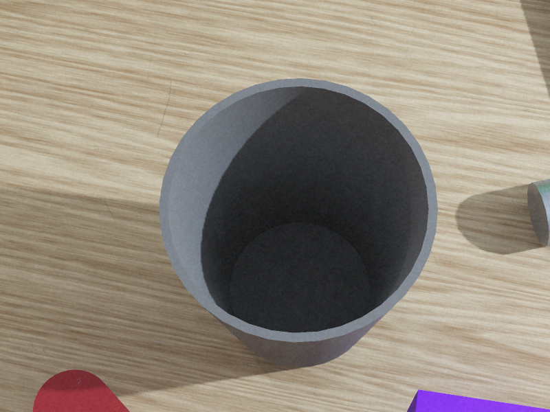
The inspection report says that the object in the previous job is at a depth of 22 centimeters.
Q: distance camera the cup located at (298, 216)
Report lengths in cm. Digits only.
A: 49
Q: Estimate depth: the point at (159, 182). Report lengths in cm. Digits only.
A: 51
